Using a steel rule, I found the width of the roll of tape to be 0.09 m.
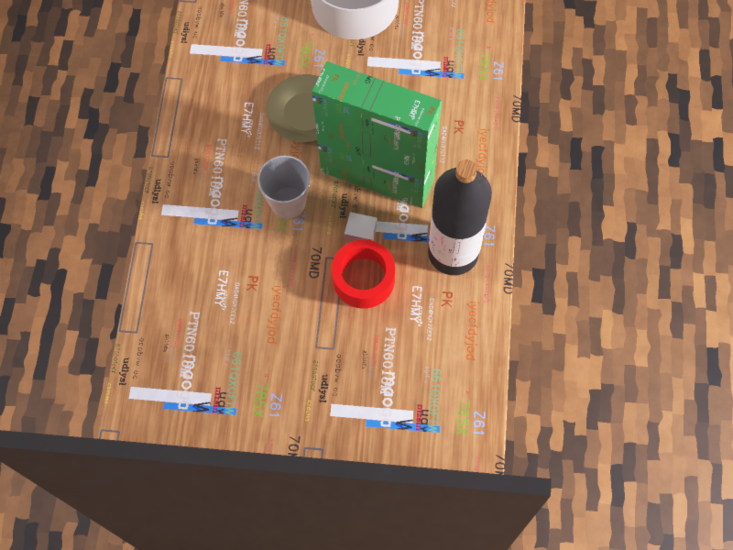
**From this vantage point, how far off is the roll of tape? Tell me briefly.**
The roll of tape sits 1.6 m from the camera.

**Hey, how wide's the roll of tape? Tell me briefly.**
Measured across, the roll of tape comes to 0.09 m.

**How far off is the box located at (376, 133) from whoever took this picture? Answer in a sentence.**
Seen from the camera, the box located at (376, 133) lies at a depth of 1.49 m.

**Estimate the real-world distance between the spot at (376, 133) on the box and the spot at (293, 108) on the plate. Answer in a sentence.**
A straight line from the spot at (376, 133) on the box to the spot at (293, 108) on the plate would be 0.27 m long.

